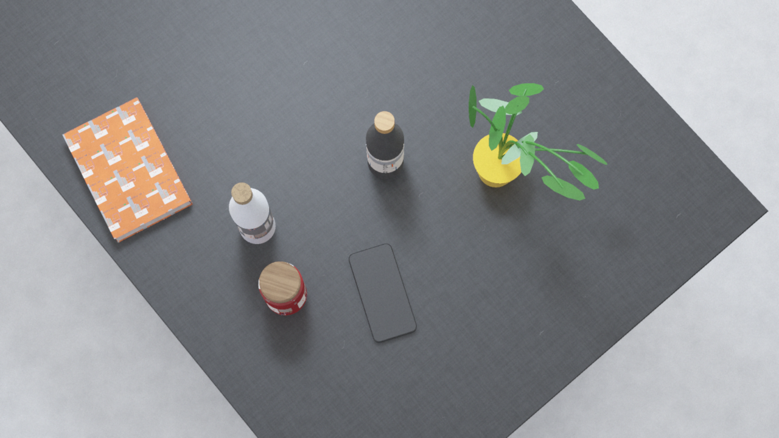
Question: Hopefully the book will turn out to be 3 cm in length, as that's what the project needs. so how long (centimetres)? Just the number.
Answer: 21

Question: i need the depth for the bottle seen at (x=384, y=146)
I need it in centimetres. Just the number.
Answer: 203

